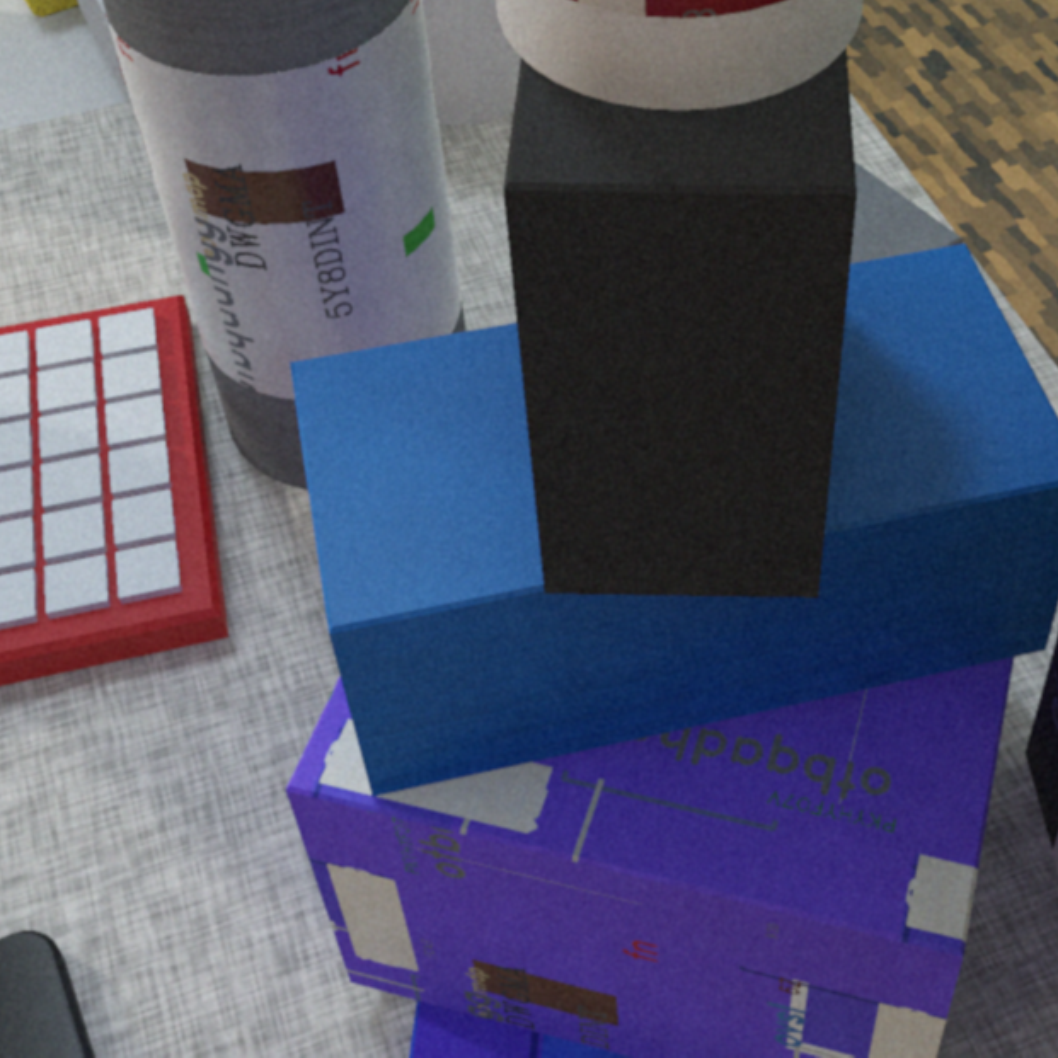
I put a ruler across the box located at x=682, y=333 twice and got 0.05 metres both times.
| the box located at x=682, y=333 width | 0.05 metres |
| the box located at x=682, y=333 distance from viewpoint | 0.27 metres |
